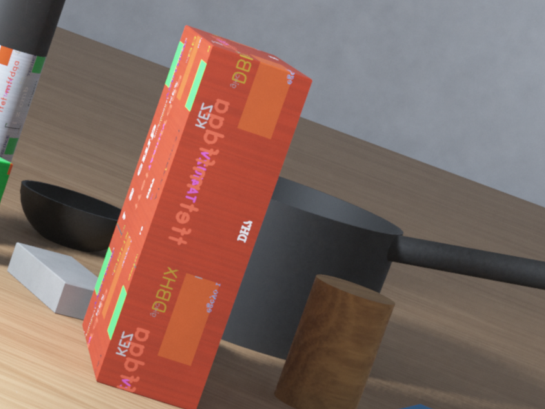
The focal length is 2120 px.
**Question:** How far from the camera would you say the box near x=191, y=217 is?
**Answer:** 1.32 m

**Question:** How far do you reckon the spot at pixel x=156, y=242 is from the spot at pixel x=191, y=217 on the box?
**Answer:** 0.03 m

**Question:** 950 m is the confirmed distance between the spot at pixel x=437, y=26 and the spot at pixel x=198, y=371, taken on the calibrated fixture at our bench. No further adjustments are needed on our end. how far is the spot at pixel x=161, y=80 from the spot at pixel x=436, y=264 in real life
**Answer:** 2.49 m

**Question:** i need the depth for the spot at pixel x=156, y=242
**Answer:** 1.32 m

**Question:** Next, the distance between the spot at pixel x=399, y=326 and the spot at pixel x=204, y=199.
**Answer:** 0.72 m

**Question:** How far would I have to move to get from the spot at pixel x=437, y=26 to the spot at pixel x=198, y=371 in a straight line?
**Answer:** About 3.11 m, going by the photo. Is 950 m a typo?

